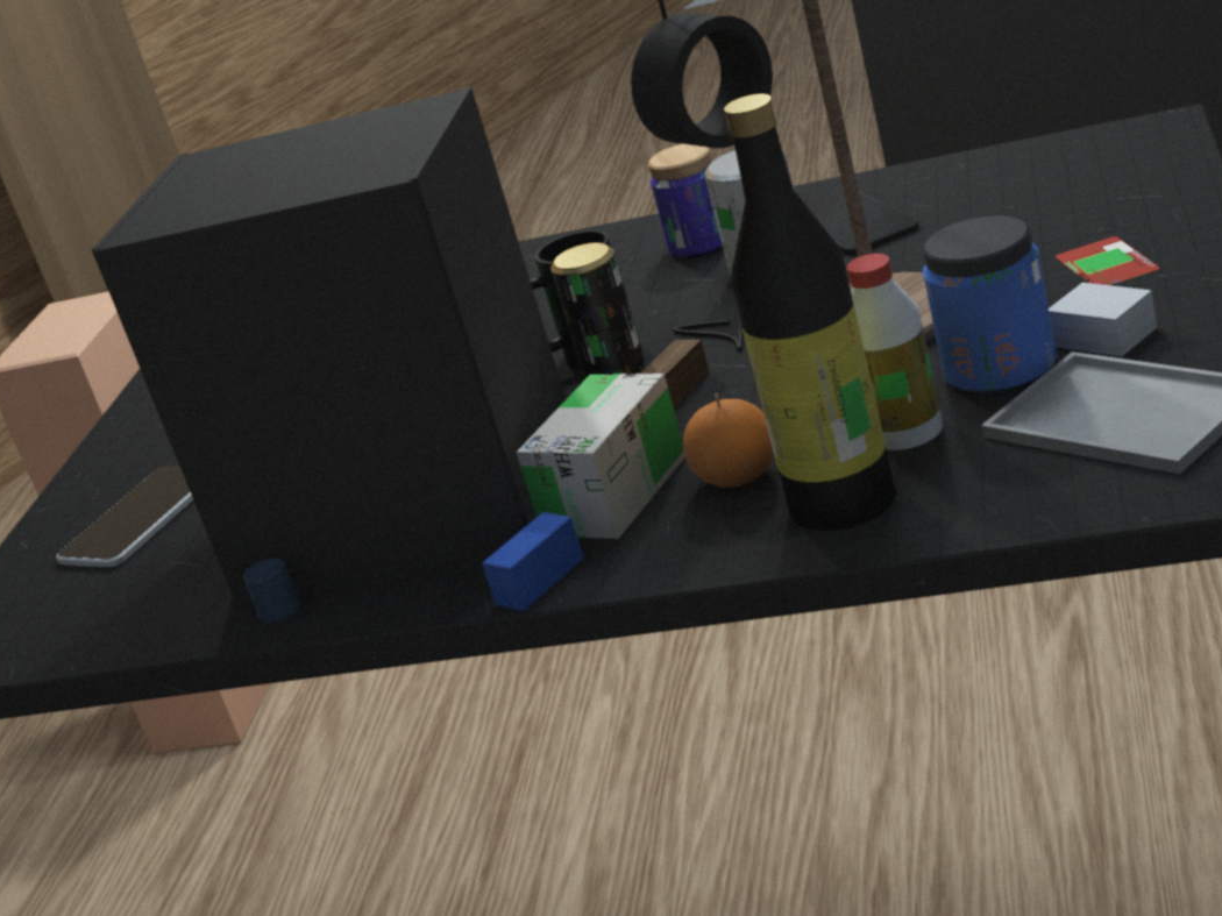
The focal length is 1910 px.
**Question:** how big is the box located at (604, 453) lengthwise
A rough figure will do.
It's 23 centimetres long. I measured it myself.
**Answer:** 23 centimetres

